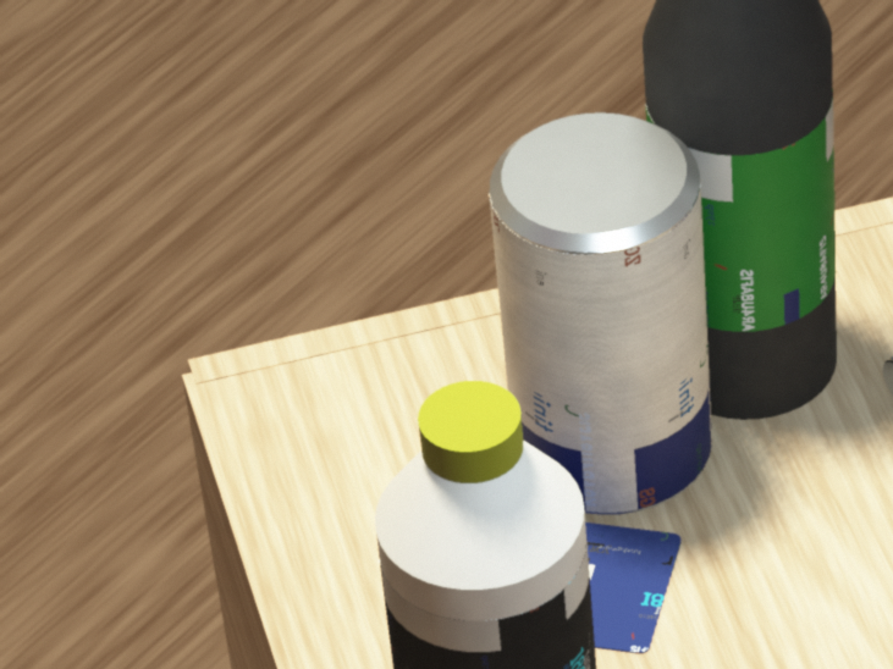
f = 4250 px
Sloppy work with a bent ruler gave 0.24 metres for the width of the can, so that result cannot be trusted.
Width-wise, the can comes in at 0.06 metres.
